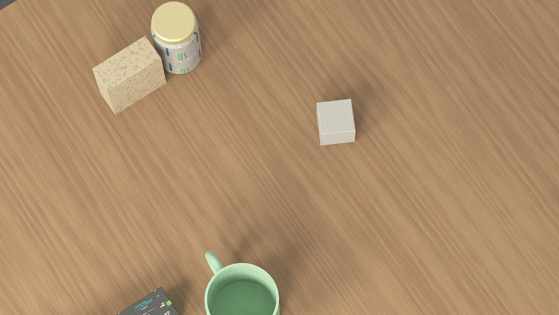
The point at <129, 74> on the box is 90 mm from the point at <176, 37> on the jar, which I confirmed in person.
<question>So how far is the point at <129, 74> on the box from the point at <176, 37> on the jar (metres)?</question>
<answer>0.09 metres</answer>
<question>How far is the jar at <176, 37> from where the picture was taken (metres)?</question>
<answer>2.33 metres</answer>
